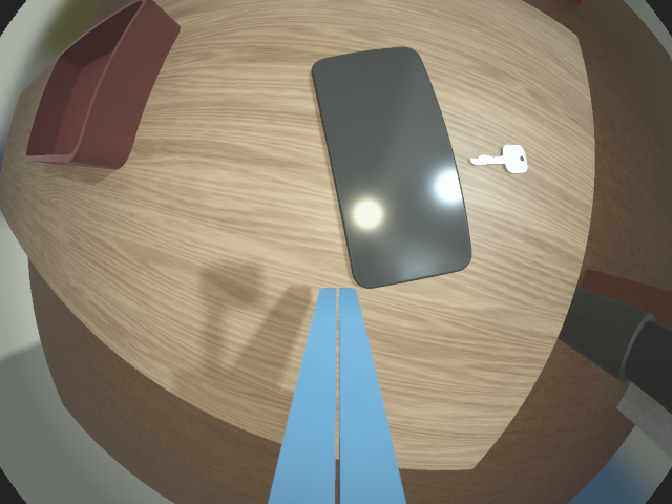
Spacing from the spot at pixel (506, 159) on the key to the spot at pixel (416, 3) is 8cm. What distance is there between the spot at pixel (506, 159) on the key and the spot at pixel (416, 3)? That's given as 8cm.
